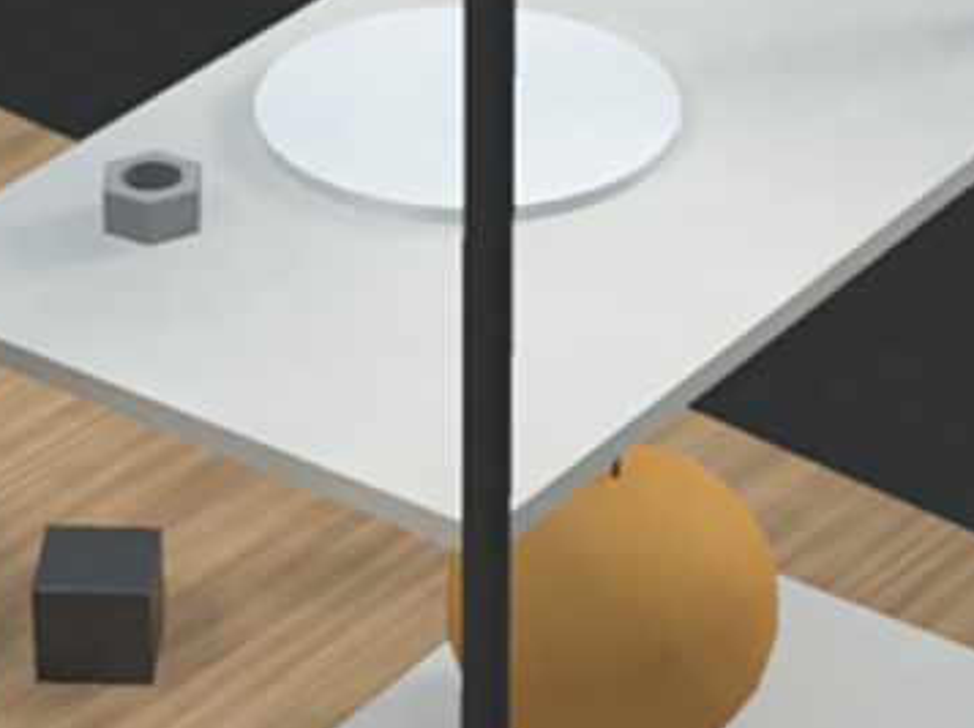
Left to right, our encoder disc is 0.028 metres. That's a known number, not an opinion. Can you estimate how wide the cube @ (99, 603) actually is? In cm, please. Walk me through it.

Distance from the camera ≈ 113.9 cm
Endpoints: (30, 603), (164, 607)
Apparent size = √((164 − 30)² + (607 − 603)²) = 134 px
Focal length ≈ 4620 px
Actual size = distance from the camera × apparent size / focal length = 113.9 × 134 / 4620 = 3.3 cm
